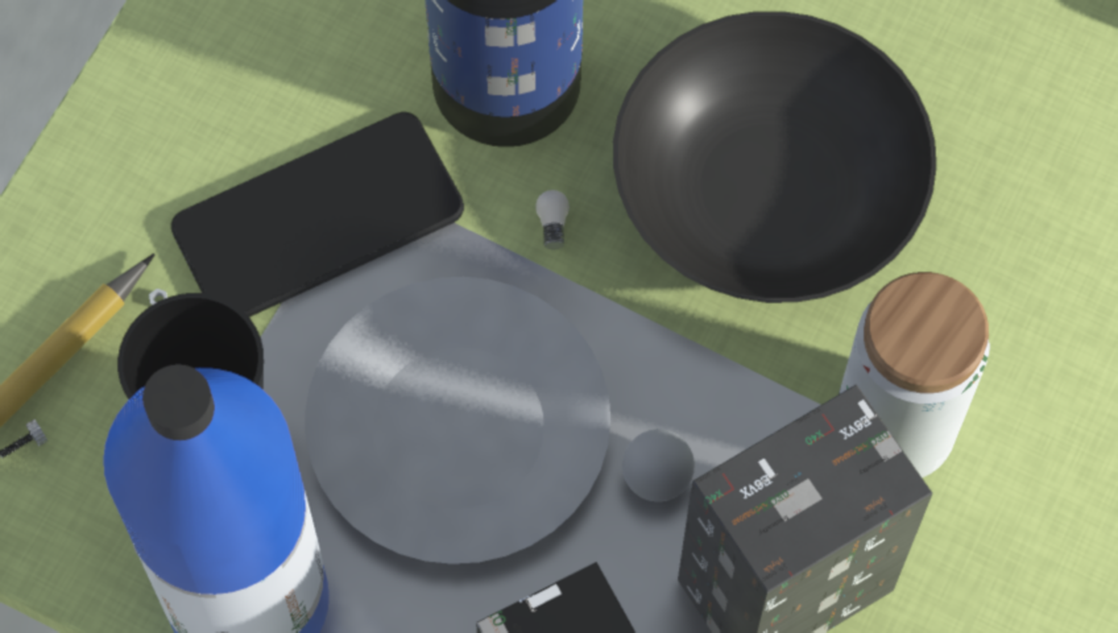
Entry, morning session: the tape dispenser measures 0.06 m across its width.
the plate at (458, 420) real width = 0.17 m.
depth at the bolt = 1.52 m.
